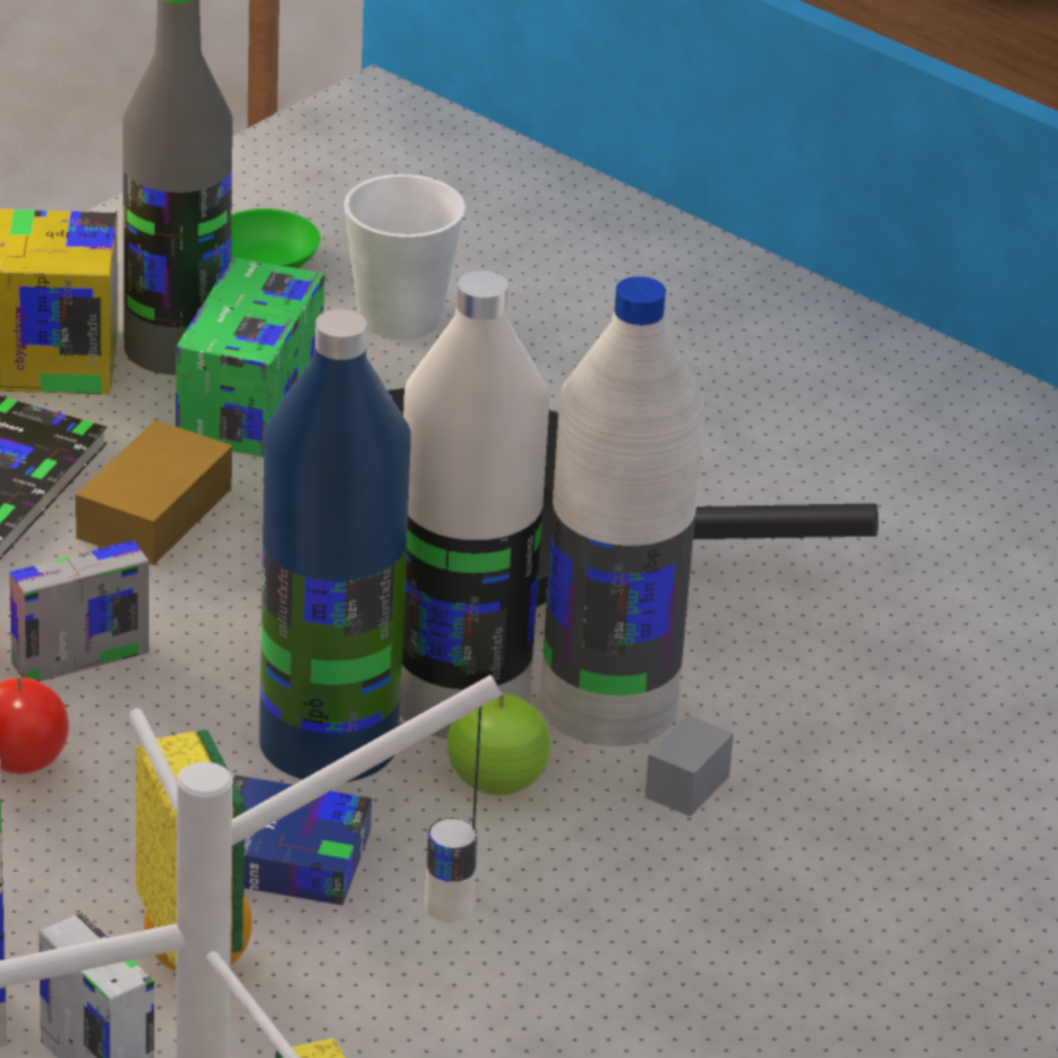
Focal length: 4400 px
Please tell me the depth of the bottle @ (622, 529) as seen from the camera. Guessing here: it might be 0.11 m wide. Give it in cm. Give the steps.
True size ≈ 8.7 cm
Edge pixels: (553, 504), (695, 517)
Size in pixels = sqrt((695 - 553)^2 + (517 - 504)^2) = 143 px
Distance from the camera = focal length * true size / size in pixels = 4400 * 8.7 / 143 = 267.7 cm
